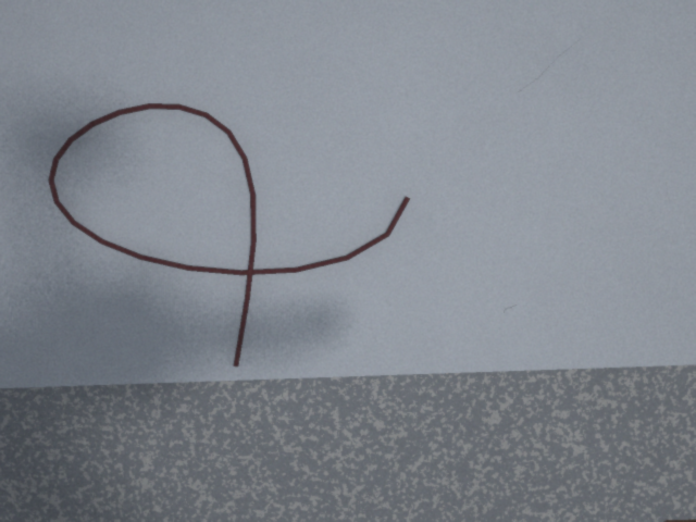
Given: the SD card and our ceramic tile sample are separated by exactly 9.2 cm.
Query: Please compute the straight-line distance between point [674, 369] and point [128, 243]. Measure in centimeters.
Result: 35.8
